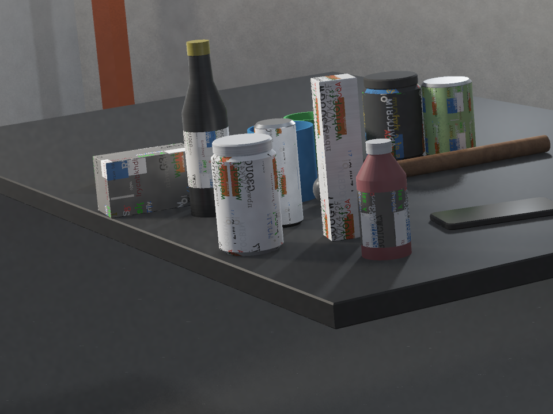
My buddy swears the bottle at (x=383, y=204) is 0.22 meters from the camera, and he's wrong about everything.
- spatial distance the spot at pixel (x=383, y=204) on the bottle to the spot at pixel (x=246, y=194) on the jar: 0.17 meters
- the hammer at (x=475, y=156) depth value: 2.73 meters
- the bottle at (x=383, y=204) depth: 2.24 meters
